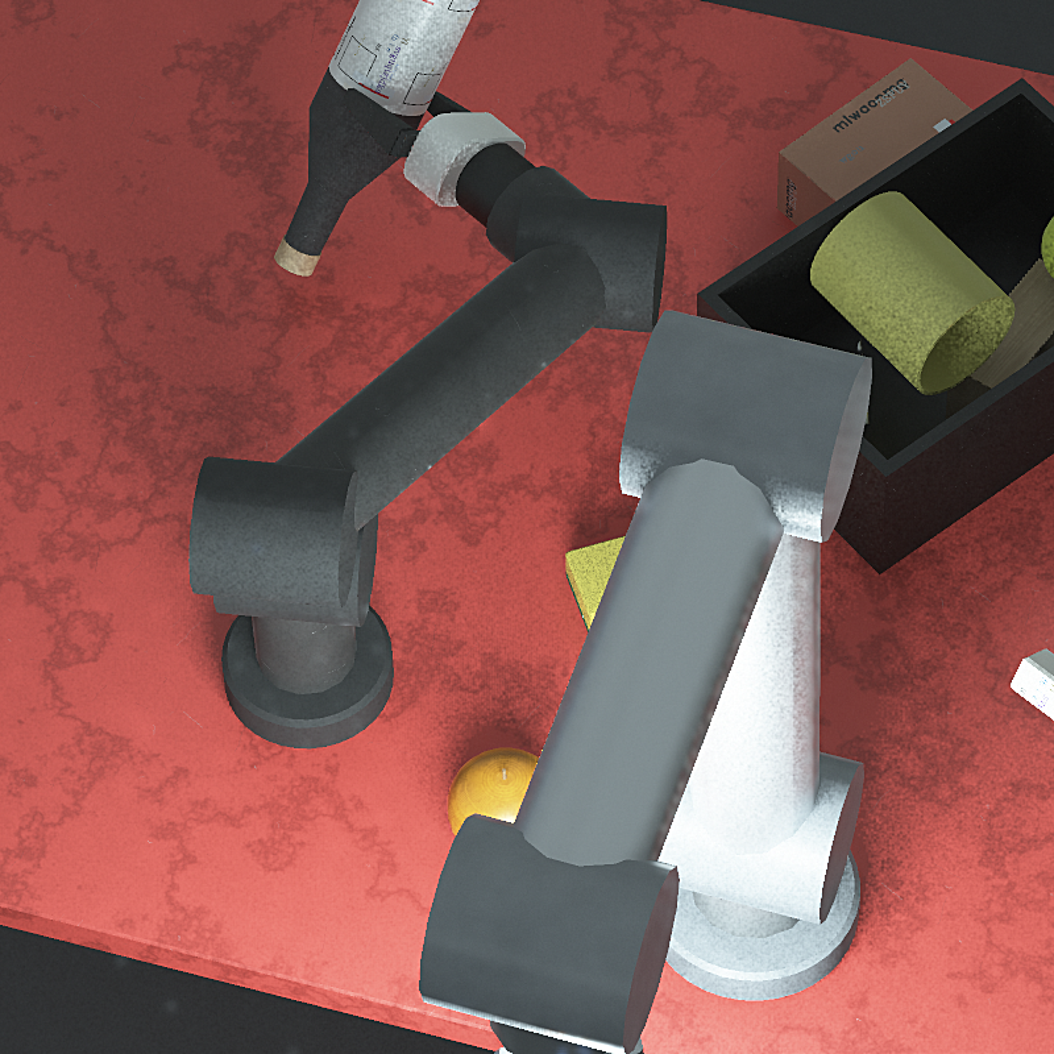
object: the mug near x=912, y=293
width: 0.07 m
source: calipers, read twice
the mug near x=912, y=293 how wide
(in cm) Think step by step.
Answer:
Actual size ≈ 7.0 cm (given)
So the width is 7.0 cm.
